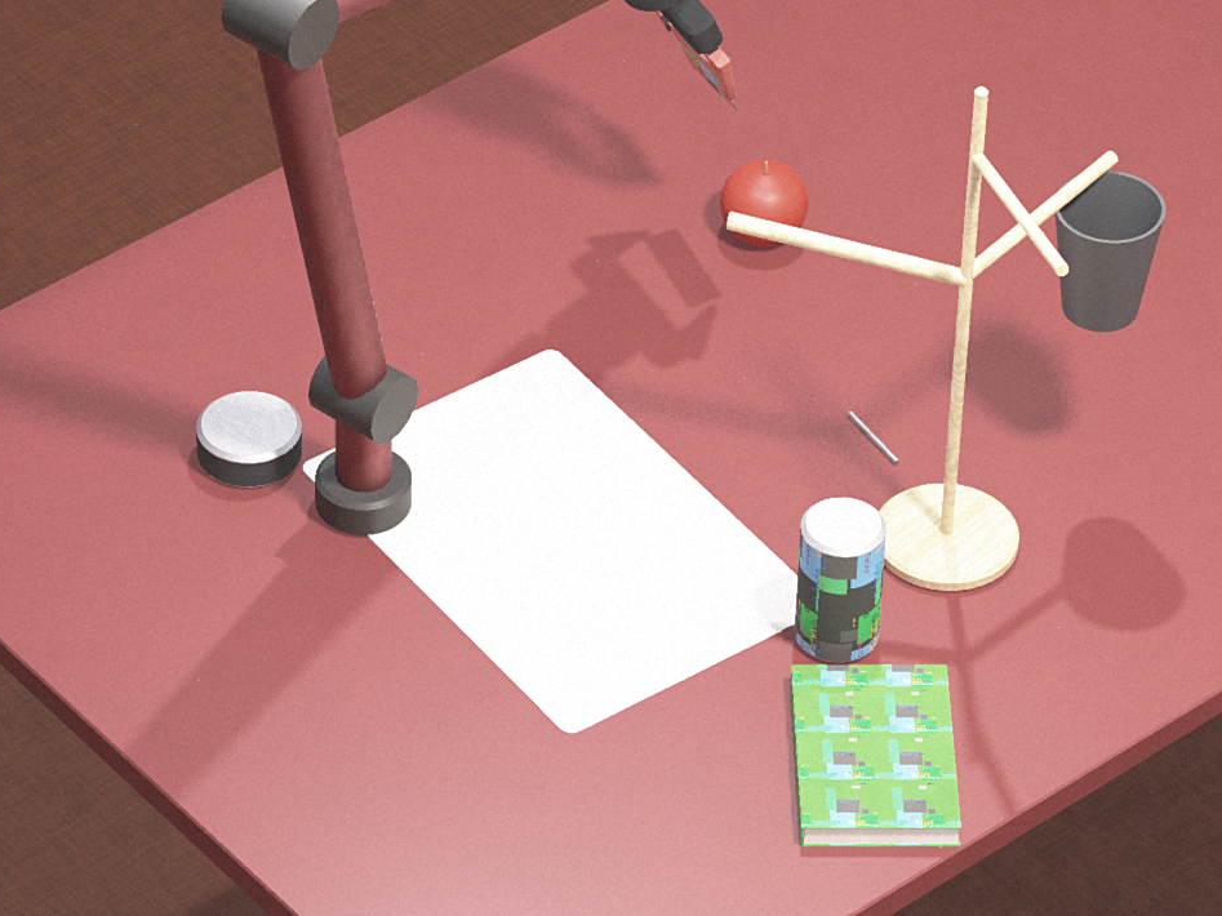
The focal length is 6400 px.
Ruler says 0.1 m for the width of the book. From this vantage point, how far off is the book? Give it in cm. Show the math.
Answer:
Real size = 10.0 cm (from the question)
Endpoints: (795, 755), (954, 755)
Size in the image = 954 - 795 = 159 px
Distance from the camera = focal length * real size / size in the image = 6400 * 10.0 / 159 = 402.5 cm
